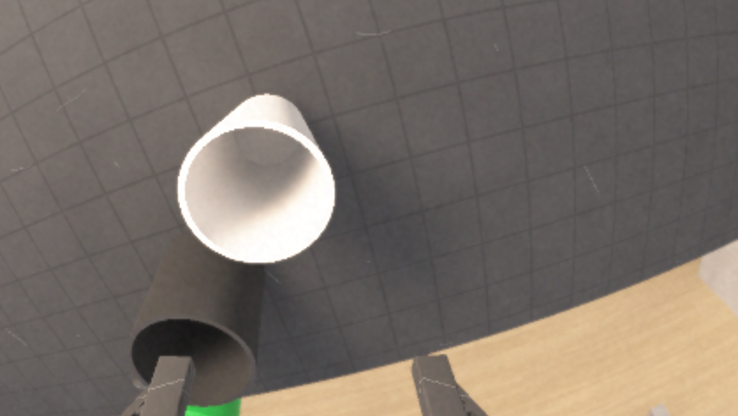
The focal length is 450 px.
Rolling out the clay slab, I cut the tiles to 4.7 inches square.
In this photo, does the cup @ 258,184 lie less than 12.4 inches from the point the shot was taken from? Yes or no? yes
